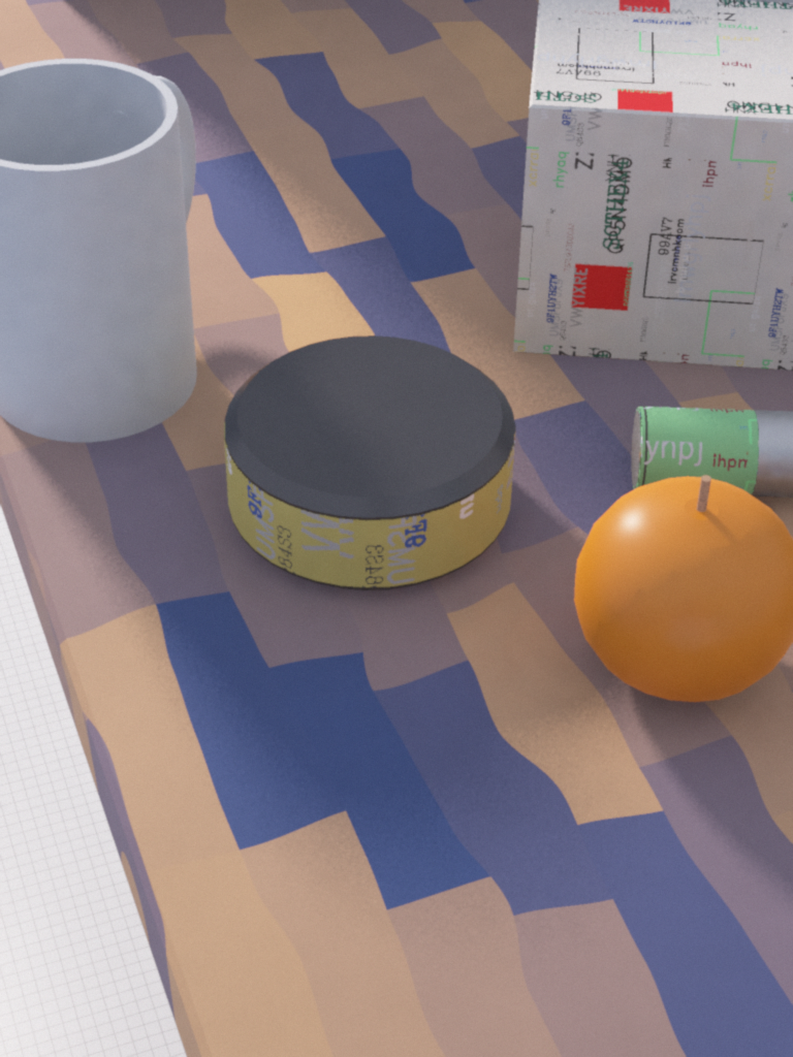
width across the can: 8 centimetres
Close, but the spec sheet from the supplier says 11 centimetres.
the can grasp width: 11 centimetres
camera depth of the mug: 72 centimetres
